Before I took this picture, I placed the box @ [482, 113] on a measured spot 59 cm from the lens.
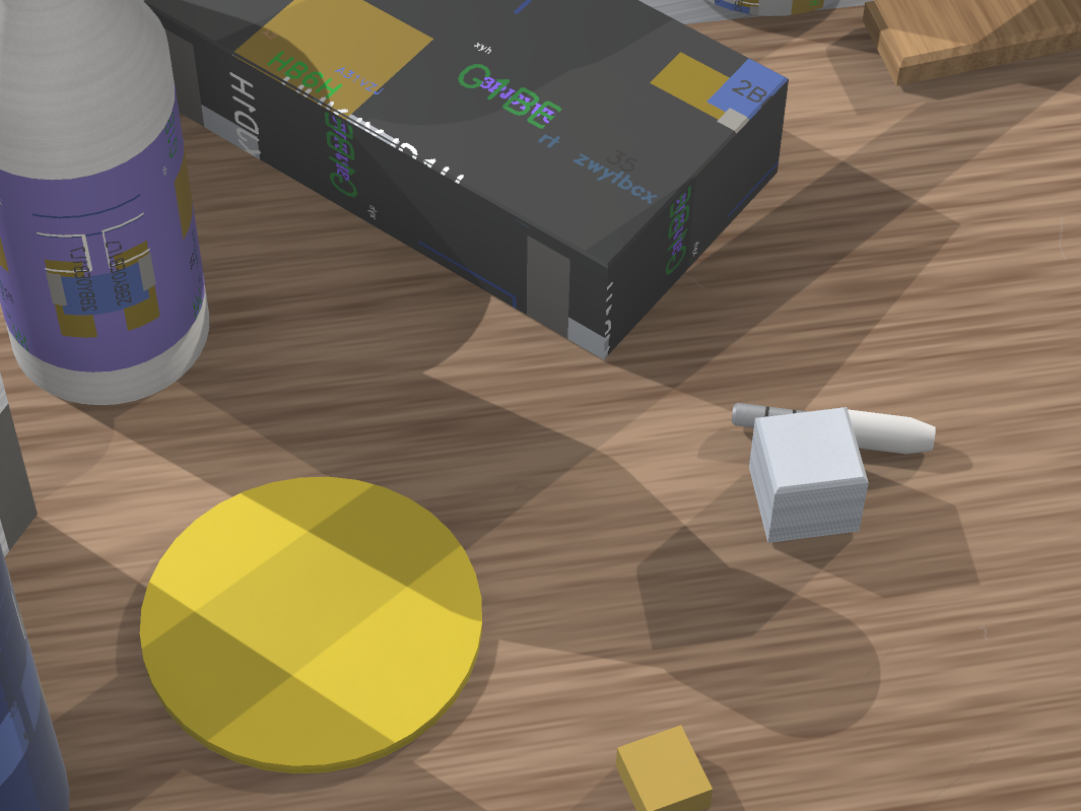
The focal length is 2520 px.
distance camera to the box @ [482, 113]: 59 cm
